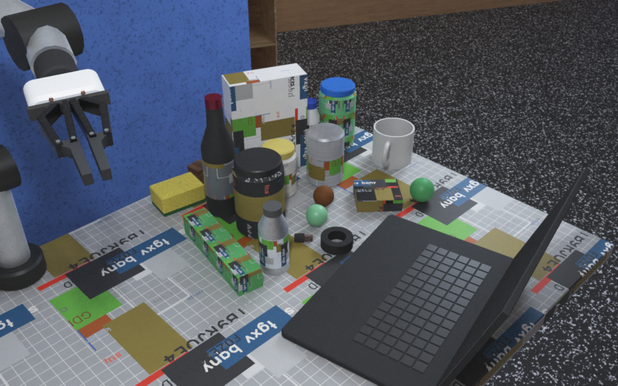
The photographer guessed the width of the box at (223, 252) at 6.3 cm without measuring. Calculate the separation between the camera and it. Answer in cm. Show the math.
Real span ≈ 5.5 cm
Opposite edges: (210, 261), (235, 240)
Apparent span = √((235 - 210)² + (261 - 240)²) = 33 px
Focal length ≈ 640 px
Distance from the camera = focal length · real span / apparent span = 640 · 5.5 / 33 = 106.7 cm
